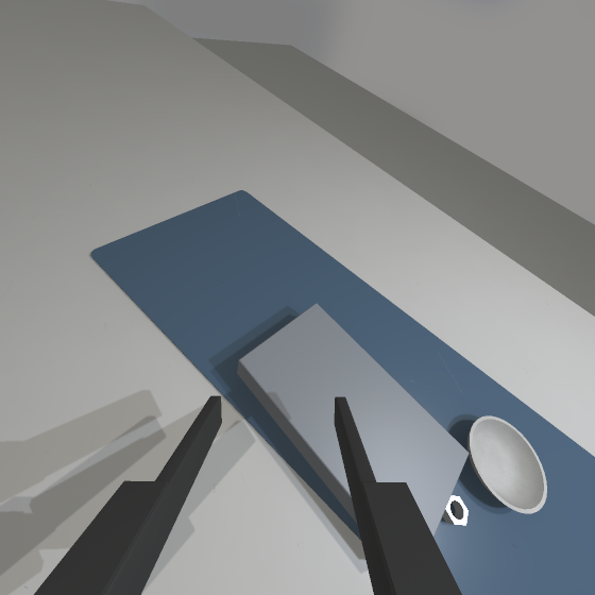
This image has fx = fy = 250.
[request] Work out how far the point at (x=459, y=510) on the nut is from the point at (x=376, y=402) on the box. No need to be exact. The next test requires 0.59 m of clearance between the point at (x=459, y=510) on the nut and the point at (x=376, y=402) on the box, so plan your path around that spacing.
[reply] 0.12 m.
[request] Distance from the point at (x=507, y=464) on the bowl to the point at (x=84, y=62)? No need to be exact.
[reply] 0.99 m.
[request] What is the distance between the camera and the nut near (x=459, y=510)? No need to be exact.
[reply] 0.22 m.
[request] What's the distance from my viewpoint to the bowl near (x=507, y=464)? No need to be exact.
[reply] 0.26 m.
